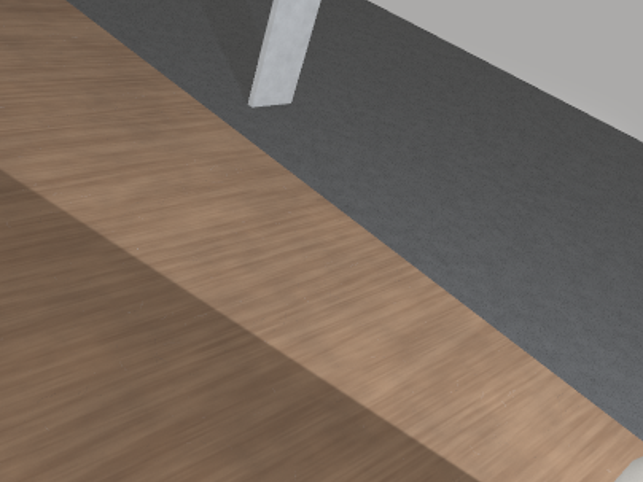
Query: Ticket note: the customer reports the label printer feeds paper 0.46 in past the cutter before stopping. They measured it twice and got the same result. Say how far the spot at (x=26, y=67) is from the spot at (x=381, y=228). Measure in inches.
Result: Around 77.5 in.
